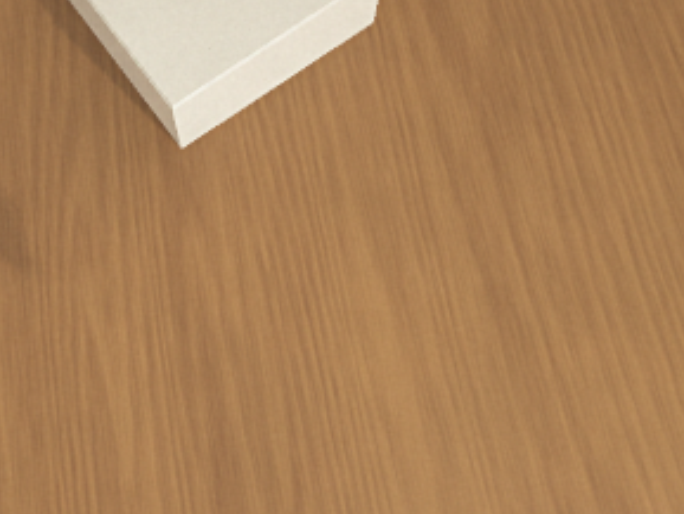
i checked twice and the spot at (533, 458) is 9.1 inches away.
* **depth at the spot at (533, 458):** 9.1 inches.
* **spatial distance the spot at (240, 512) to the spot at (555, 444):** 4.1 inches.
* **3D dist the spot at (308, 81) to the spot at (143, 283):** 3.9 inches.
